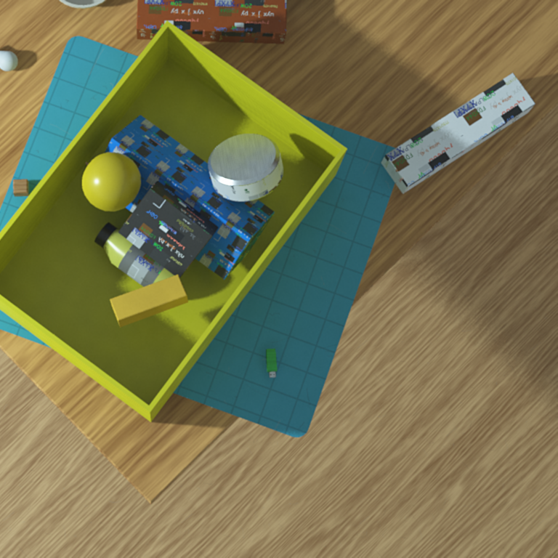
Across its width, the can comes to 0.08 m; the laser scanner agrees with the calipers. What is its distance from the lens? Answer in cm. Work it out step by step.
Physical span ≈ 8.0 cm, as given
Endpoints: (210, 177), (280, 158)
Apparent span = √((280 - 210)² + (177 - 158)²) = 73 px
Focal length ≈ 1490 px
Distance = focal length · physical span / apparent span = 1490 · 8.0 / 73 = 163.3 cm
